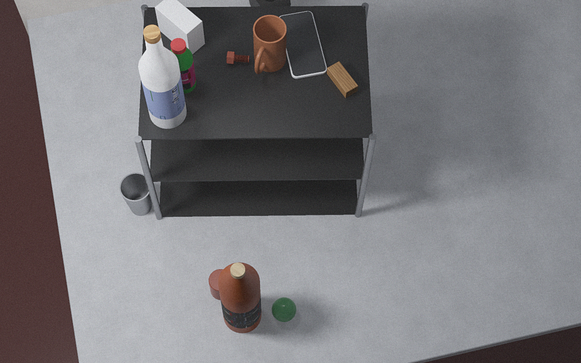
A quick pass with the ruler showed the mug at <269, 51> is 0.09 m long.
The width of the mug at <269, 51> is 0.05 m.
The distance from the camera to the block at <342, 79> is 1.55 m.
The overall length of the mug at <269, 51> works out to 0.09 m.
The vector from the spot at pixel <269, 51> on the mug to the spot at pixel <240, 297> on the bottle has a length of 0.38 m.
